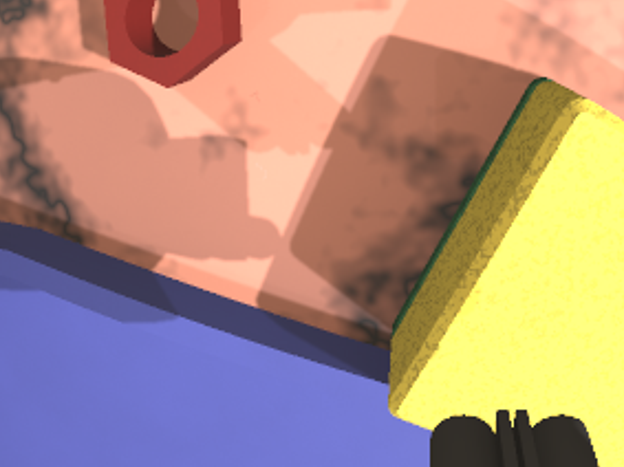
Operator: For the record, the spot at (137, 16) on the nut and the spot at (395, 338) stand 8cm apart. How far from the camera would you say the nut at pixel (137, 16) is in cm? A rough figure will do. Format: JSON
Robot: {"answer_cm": 10}
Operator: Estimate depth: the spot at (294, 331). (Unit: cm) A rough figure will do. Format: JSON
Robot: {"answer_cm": 12}
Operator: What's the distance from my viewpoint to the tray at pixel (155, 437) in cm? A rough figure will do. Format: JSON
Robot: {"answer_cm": 14}
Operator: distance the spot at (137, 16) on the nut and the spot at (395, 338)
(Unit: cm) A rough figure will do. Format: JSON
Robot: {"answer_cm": 8}
